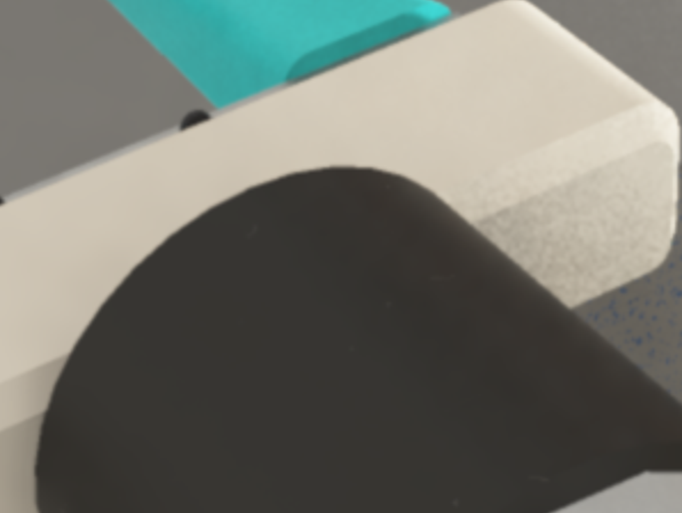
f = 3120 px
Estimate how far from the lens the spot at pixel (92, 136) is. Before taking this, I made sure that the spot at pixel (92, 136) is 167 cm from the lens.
167 cm.
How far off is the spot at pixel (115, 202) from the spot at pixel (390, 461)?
7.6 cm.
